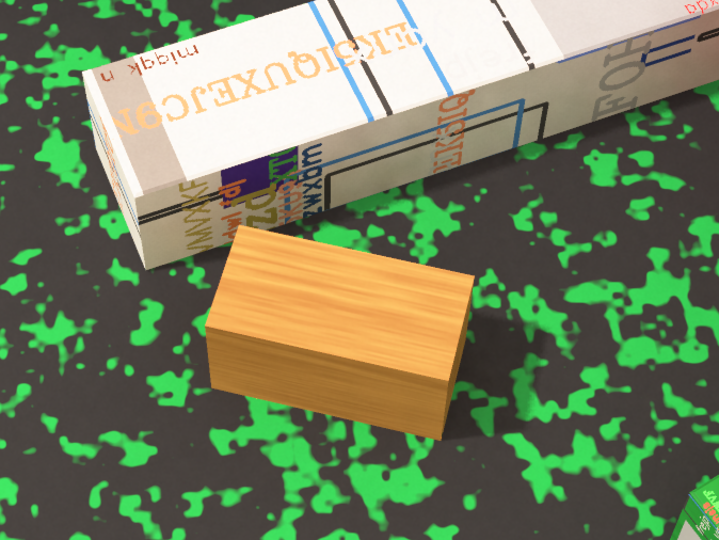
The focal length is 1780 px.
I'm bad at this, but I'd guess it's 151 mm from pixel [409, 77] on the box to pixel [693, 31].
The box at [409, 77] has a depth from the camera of 480 mm.
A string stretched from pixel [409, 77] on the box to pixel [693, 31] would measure 84 mm.
